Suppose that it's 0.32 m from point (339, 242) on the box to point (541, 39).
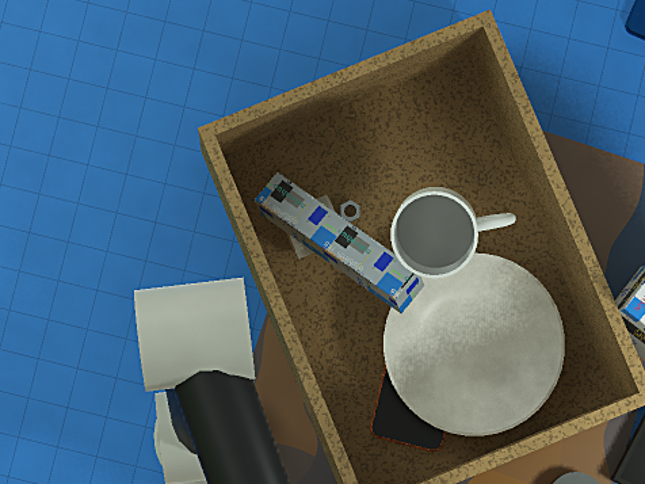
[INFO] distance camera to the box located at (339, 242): 2.62 m
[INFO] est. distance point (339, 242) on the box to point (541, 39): 0.32 m
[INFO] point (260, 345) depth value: 2.72 m
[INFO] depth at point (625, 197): 2.74 m
